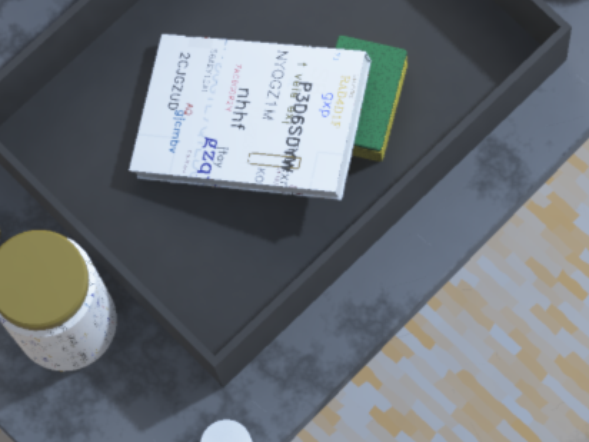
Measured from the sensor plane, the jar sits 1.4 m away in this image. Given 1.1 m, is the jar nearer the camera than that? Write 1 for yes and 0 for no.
0
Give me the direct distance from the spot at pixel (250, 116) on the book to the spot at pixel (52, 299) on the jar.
Approximately 0.2 m
